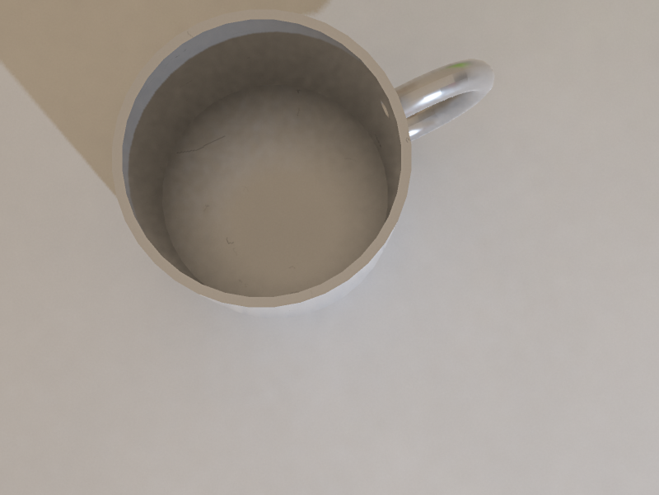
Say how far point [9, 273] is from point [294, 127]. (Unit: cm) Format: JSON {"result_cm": 11.7}
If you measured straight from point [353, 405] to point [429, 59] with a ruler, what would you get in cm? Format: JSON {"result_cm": 12.9}
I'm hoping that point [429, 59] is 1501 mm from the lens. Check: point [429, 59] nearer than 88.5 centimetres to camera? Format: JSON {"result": true}
